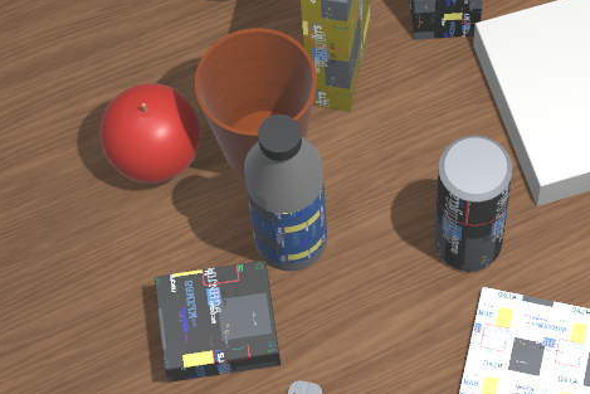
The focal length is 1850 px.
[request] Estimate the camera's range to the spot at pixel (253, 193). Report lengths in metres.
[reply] 1.33
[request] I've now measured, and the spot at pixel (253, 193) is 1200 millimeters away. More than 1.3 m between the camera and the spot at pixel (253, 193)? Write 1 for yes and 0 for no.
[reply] 0
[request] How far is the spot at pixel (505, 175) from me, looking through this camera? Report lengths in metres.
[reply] 1.18
